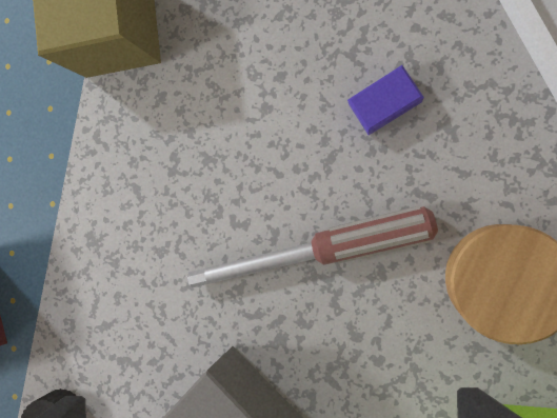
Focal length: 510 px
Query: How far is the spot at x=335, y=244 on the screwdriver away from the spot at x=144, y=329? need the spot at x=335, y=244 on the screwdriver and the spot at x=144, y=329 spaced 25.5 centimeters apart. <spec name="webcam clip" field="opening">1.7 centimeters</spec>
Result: 11.5 centimeters
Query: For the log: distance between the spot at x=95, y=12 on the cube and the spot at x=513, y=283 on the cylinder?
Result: 22.2 centimeters
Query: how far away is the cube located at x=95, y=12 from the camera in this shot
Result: 23.3 centimeters
